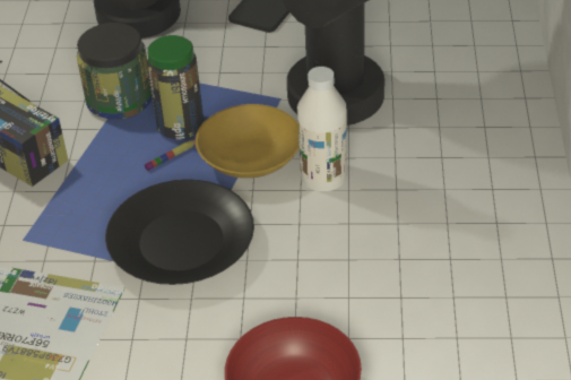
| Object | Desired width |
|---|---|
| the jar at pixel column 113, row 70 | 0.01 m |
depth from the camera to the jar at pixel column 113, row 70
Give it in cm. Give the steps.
Physical size ≈ 8.6 cm
Opposite edges: (80, 77), (146, 64)
Apparent size = √((146 - 80)² + (77 - 64)²) = 67 px
Focal length ≈ 1210 px
Distance = focal length × physical size / apparent size = 1210 × 8.6 / 67 = 155.3 cm
